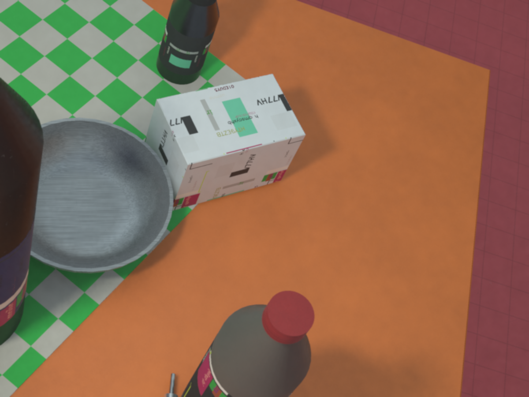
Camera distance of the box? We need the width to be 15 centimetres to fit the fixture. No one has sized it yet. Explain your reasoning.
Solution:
Physical size ≈ 12.3 cm
Opposite edges: (158, 156), (296, 118)
Apparent size = √((296 - 158)² + (156 - 118)²) = 143 px
Focal length ≈ 920 px
Depth = focal length × physical size / apparent size = 920 × 12.3 / 143 = 79.1 cm
